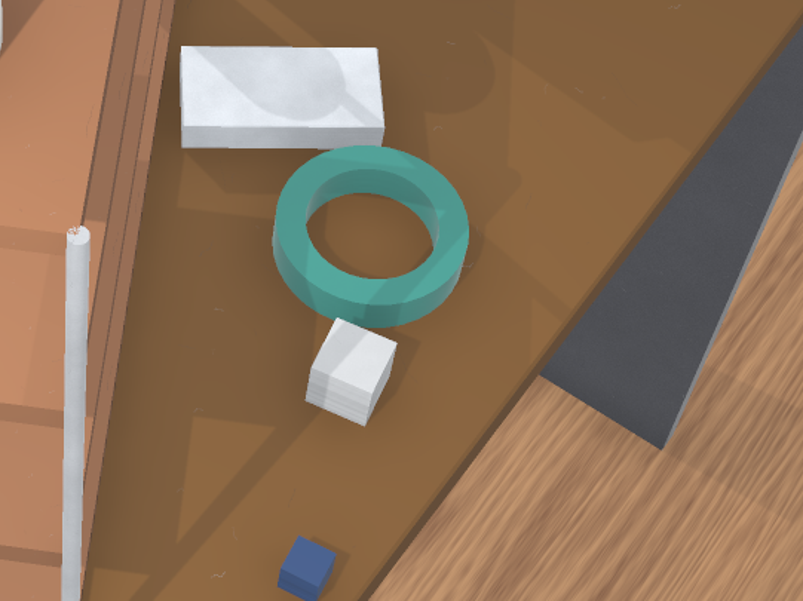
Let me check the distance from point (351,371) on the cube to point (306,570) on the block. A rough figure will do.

approximately 5 in

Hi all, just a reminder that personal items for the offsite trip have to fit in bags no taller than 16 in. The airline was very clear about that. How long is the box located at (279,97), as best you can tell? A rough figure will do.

approximately 5 in

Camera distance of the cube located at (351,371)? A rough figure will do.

approximately 49 in

